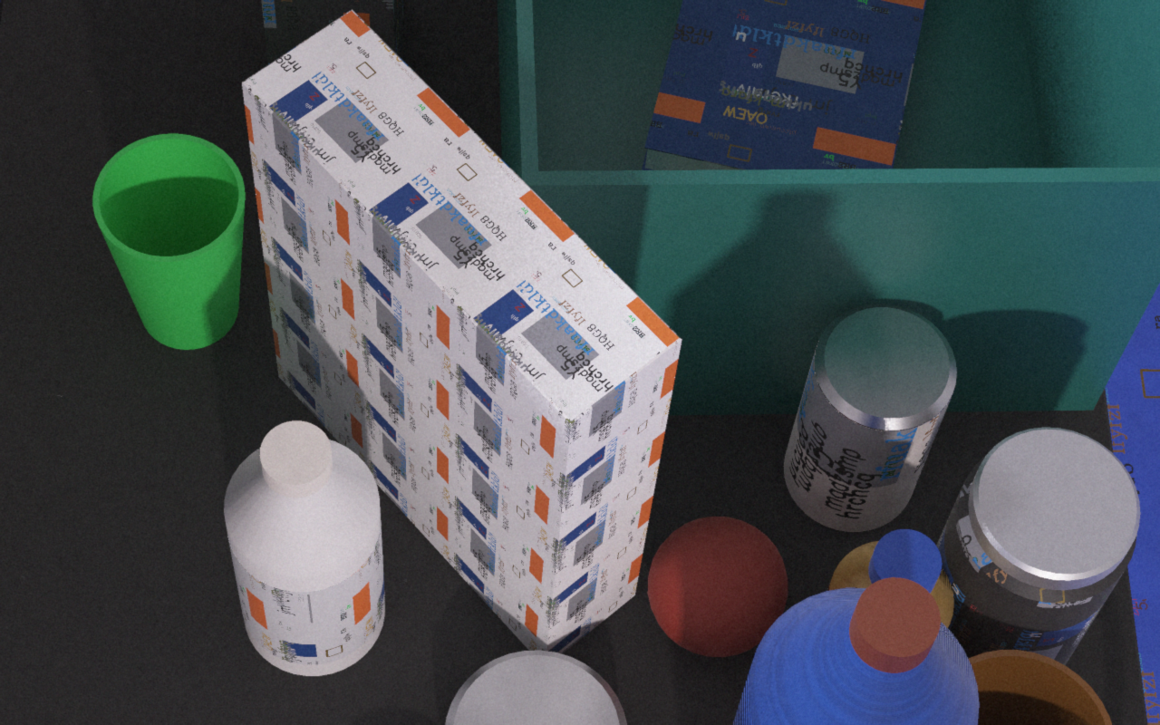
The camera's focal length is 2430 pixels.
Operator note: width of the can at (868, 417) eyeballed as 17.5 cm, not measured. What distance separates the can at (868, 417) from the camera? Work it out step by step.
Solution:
Real size ≈ 6.4 cm
Edges: (802, 396), (933, 440)
Apparent size = √((933 − 802)² + (440 − 396)²) = 138 px
Distance = focal length × real size / apparent size = 2430 × 6.4 / 138 = 112.7 cm
